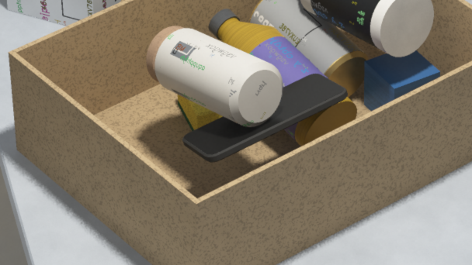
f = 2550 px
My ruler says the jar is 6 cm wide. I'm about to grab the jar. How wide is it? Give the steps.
Physical span = 6.0 cm (given)
So the width is 6.0 cm.
